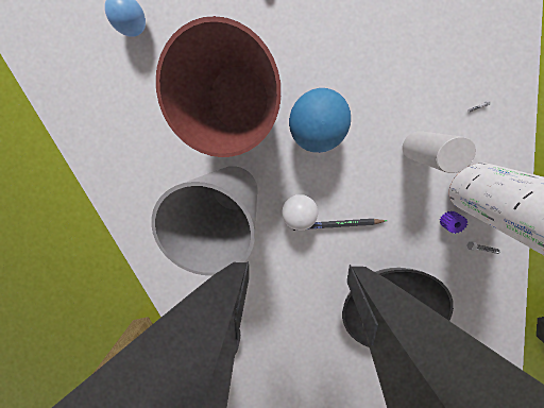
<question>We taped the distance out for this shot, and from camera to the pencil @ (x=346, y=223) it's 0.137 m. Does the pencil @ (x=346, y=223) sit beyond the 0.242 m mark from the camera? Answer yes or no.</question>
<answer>no</answer>
